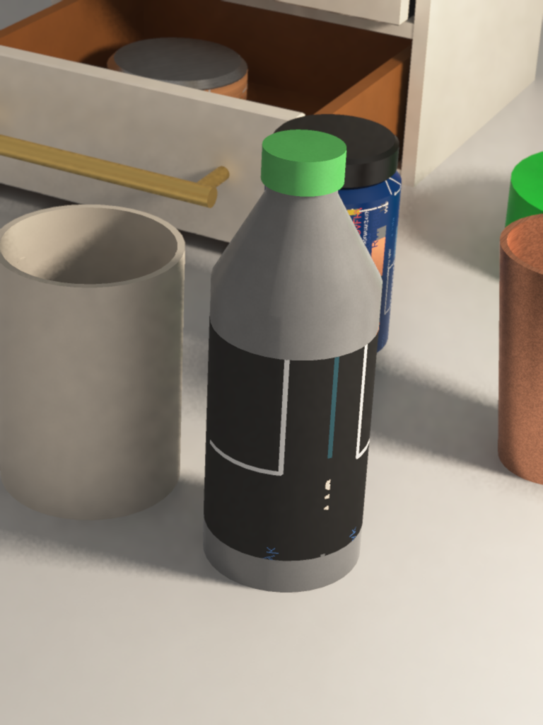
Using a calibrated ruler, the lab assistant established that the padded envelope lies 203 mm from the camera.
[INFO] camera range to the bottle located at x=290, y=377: 635 mm.
